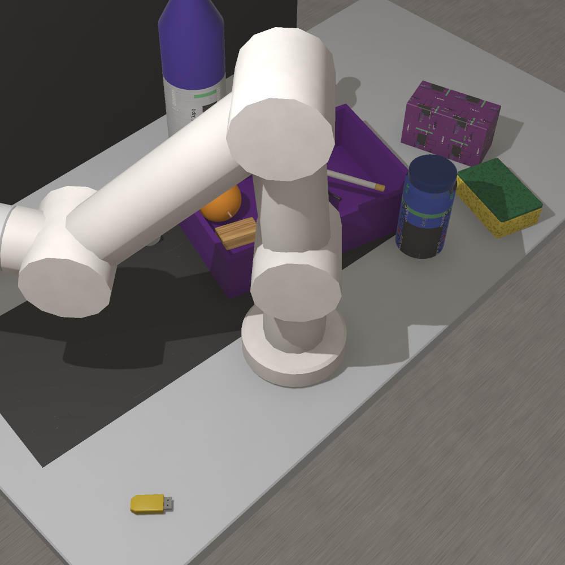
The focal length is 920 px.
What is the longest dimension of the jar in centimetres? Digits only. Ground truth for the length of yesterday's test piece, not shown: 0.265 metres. 14.7
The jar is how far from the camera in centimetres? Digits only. 119.7
